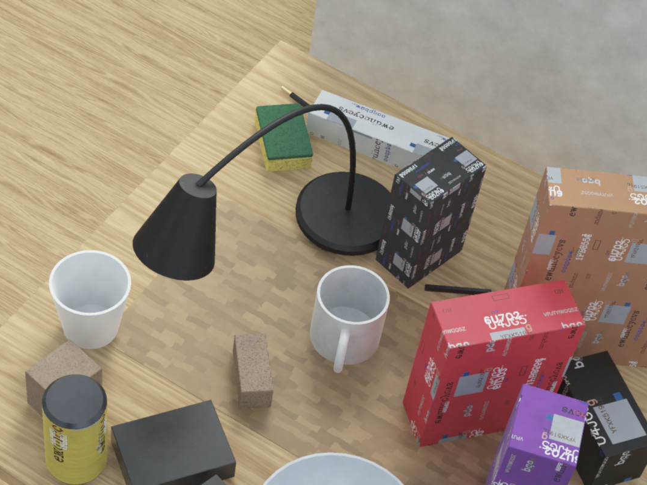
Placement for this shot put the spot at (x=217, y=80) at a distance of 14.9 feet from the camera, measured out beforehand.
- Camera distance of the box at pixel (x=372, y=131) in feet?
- 8.7 feet
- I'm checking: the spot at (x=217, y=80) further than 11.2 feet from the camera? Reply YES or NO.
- YES
